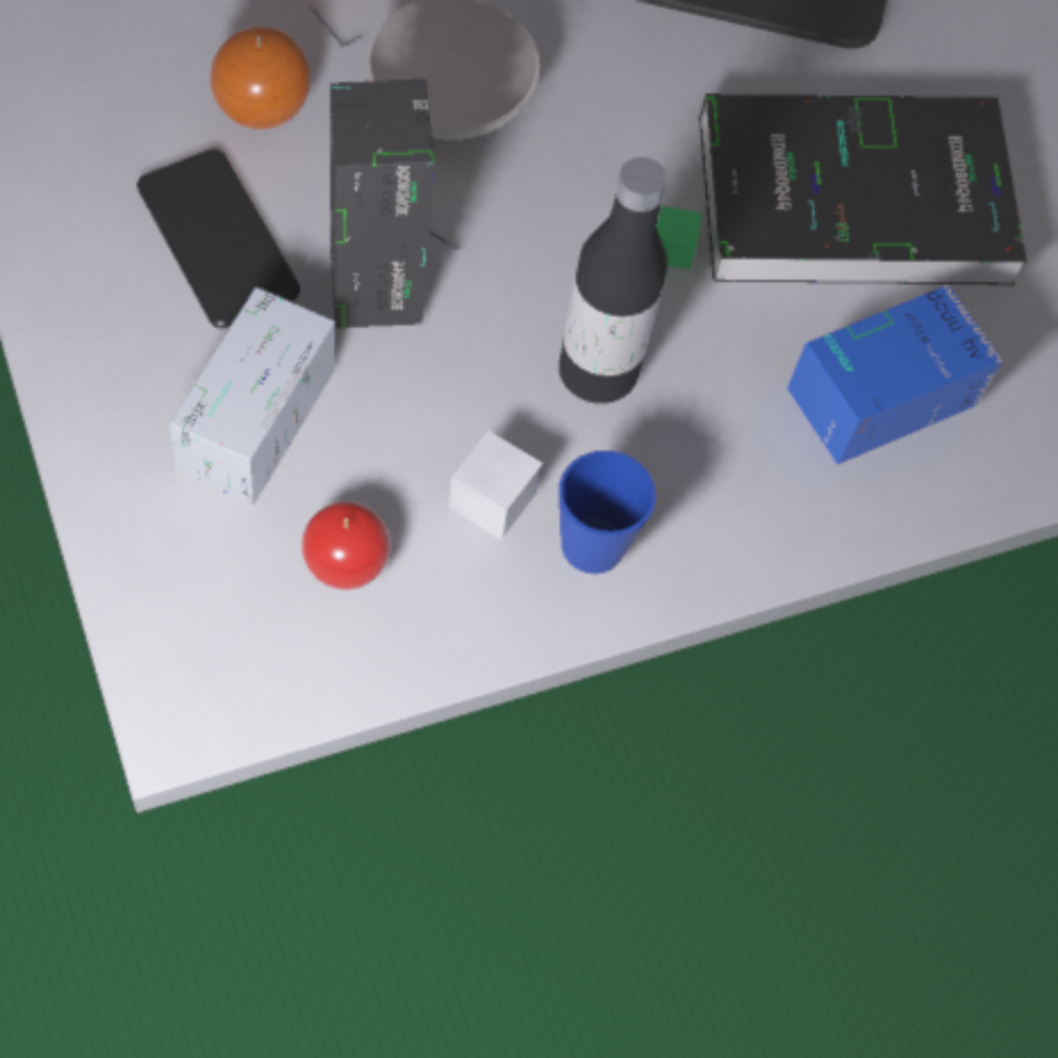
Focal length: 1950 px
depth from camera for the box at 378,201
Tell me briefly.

1.32 meters.

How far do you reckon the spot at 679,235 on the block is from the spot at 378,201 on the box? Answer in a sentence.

My estimate is 0.27 meters.

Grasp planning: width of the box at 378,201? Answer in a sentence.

It's about 0.07 meters across.

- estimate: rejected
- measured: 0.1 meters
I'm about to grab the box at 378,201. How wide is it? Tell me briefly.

From what you told me, 0.1 meters.

